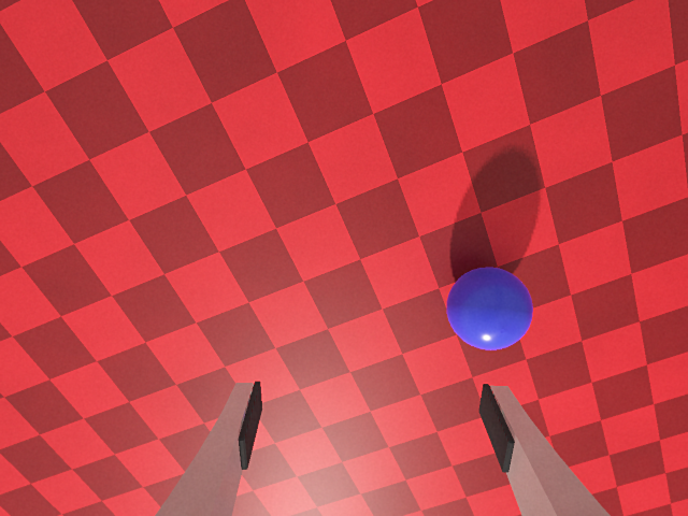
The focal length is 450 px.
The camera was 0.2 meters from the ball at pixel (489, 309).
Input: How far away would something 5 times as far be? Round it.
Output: Going by the figure you gave, it's 1 meter.
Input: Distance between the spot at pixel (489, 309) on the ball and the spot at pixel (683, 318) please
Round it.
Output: 0.13 meters
